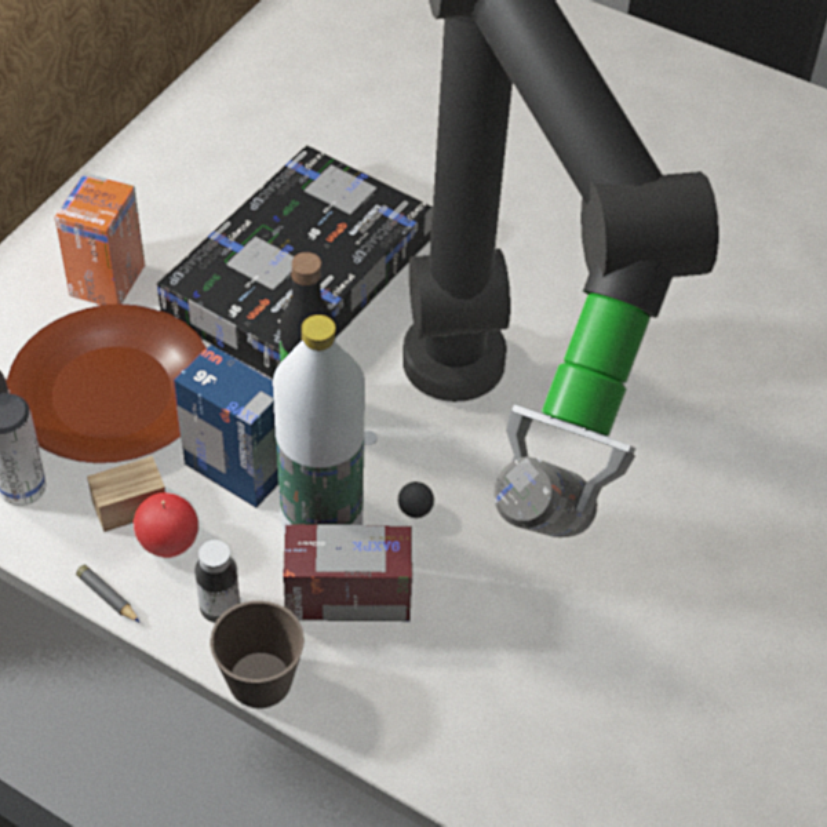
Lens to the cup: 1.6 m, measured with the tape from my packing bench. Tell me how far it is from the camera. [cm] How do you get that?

Depth ≈ 160.0 cm (as stated)
Answer: 160.0 cm
